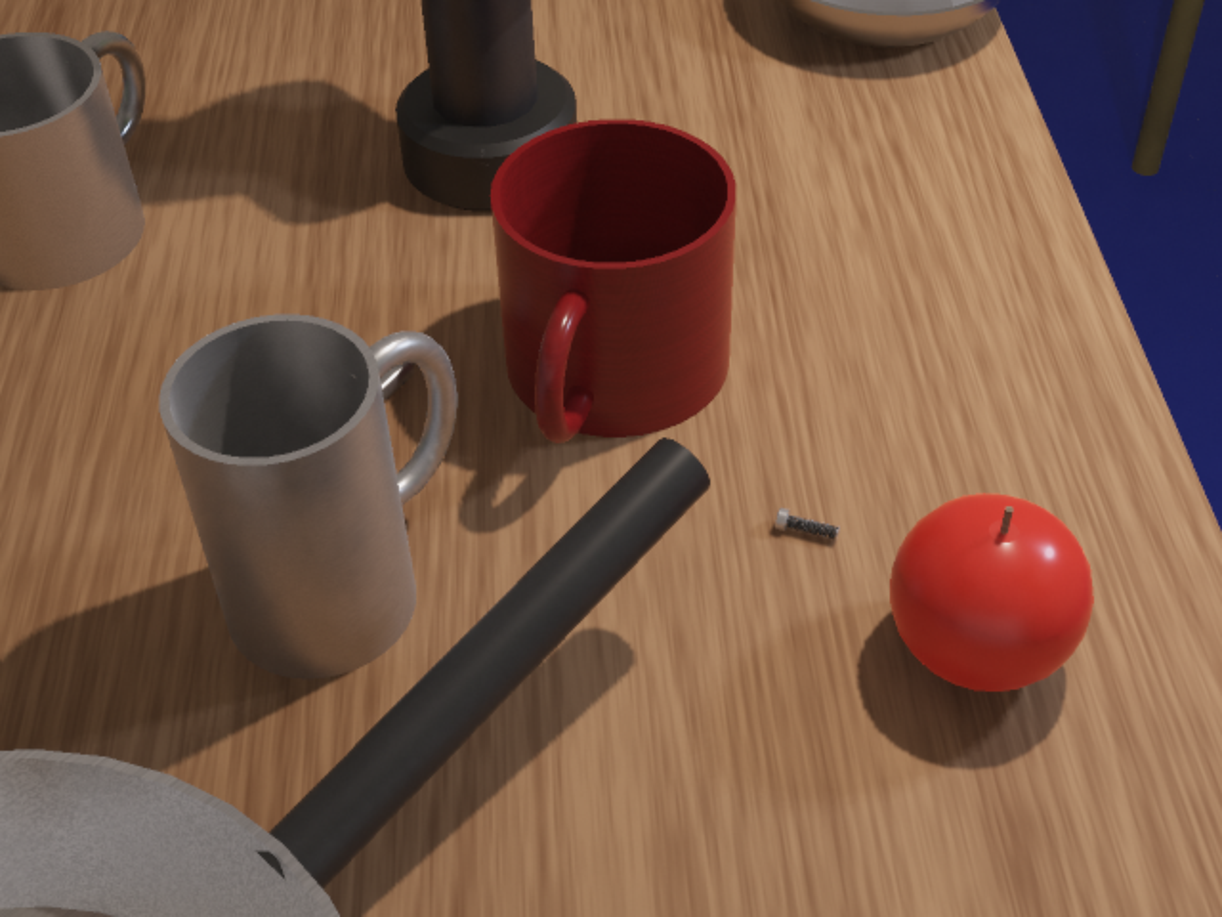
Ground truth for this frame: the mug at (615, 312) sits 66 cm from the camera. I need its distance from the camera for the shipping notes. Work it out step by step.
Distance ≈ 66.0 cm (given)
There's nothing to calculate: the depth is 66.0 cm.
